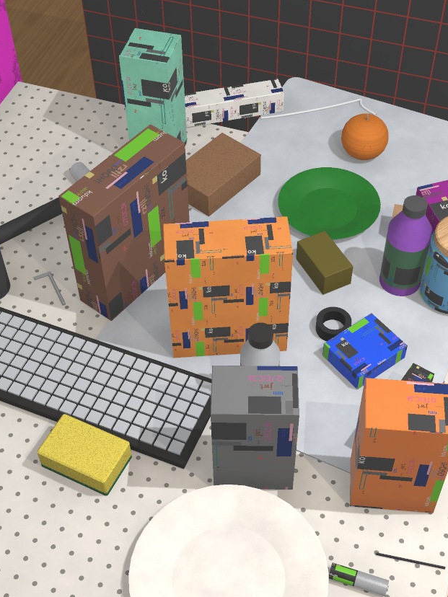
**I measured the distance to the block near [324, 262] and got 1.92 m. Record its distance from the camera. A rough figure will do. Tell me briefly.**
Along the camera's viewing axis, the block near [324, 262] is 1.92 m out.

